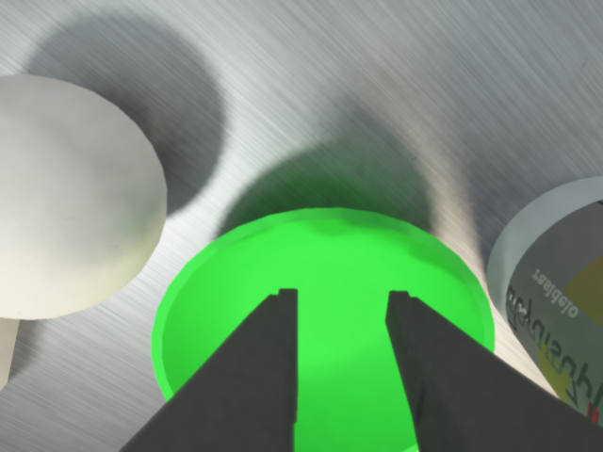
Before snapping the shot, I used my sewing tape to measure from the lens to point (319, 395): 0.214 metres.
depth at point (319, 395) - 0.214 metres.
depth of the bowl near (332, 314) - 0.202 metres.
